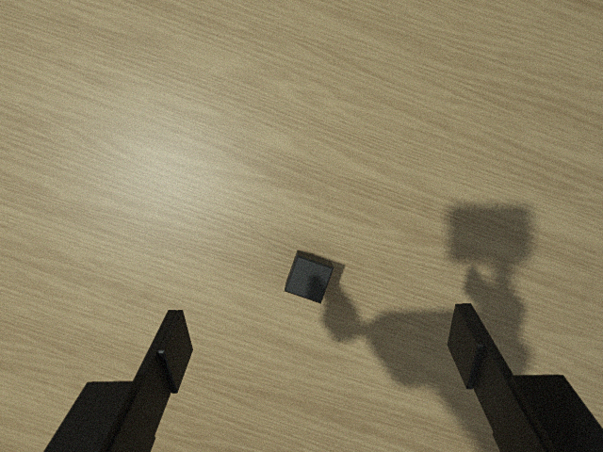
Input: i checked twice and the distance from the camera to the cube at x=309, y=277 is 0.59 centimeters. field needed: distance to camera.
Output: 0.59 centimeters can't be right. It looks like about 26.6 centimeters.
